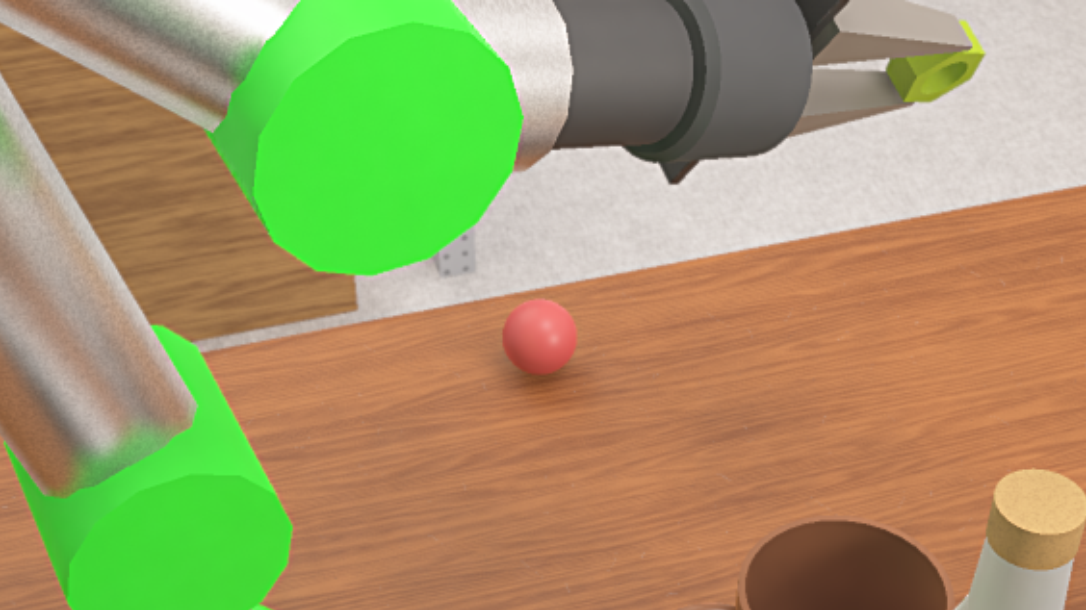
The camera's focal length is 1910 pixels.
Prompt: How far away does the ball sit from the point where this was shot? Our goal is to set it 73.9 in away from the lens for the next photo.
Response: 39.1 in

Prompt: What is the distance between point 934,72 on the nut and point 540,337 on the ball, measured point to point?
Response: 11.4 in

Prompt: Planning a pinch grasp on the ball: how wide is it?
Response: 1.5 in

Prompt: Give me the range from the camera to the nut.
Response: 30.1 in

